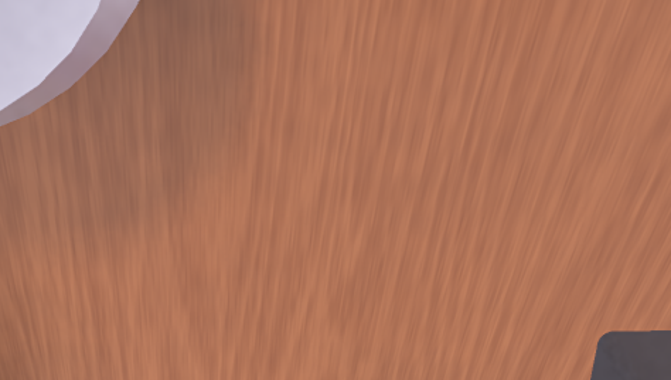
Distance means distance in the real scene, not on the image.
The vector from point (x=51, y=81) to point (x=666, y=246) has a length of 0.121 meters.
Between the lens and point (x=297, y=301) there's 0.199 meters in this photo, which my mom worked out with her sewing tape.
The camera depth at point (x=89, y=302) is 0.198 meters.
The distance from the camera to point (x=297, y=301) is 0.199 meters.
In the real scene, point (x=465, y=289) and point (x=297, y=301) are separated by 0.037 meters, point to point.
